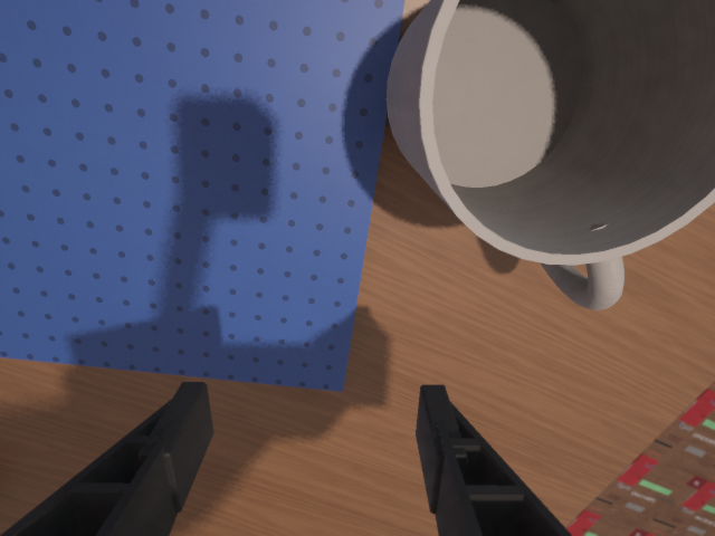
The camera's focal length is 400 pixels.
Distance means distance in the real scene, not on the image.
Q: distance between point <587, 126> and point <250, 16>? 0.142 m
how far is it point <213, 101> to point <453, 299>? 0.15 m
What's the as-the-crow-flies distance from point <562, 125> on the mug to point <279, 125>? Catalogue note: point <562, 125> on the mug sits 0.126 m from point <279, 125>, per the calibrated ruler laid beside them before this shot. 0.126 m
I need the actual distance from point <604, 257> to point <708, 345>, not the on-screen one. 0.192 m
